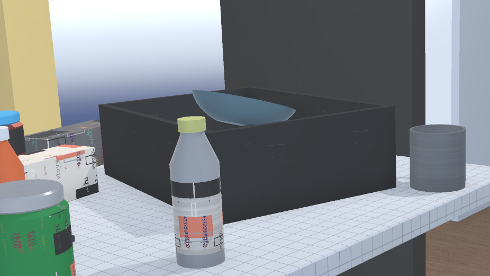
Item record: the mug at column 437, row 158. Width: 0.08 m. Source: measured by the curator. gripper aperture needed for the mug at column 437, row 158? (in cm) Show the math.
Real size ≈ 8.0 cm (from the question)
So the width is 8.0 cm.
